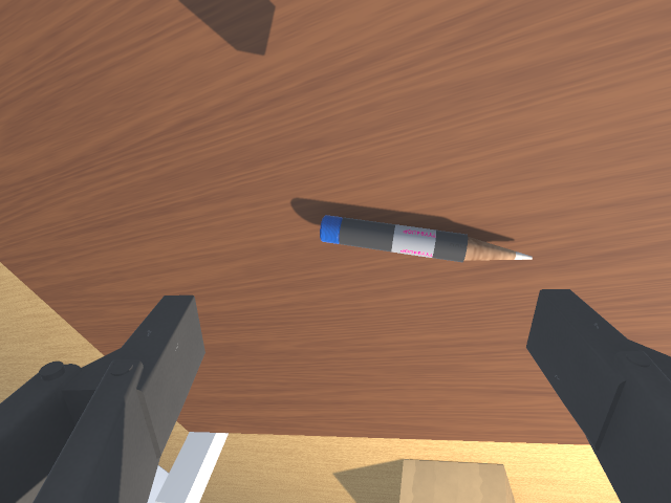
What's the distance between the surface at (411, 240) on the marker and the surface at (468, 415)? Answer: Approx. 0.191 m
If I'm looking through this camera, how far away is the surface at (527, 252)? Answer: Approx. 0.213 m
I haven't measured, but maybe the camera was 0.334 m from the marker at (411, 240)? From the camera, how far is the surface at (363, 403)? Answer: Approx. 0.349 m
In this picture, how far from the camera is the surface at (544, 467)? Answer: Approx. 1.606 m
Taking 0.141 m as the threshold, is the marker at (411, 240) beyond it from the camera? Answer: Yes
